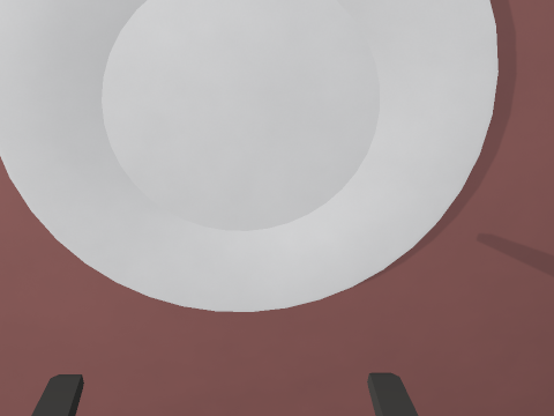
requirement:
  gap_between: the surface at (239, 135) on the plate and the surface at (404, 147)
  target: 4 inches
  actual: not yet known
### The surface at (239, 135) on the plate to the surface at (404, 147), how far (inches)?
3.6

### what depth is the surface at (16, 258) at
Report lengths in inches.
12.4

